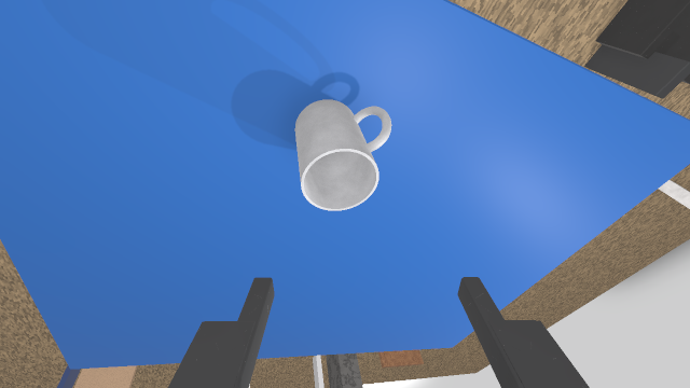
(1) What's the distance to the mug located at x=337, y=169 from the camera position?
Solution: 38.1 cm.
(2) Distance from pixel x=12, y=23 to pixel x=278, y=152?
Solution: 26.8 cm.
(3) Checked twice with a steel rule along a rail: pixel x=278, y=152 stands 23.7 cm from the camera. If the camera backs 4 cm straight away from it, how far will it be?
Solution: 27.7 cm.
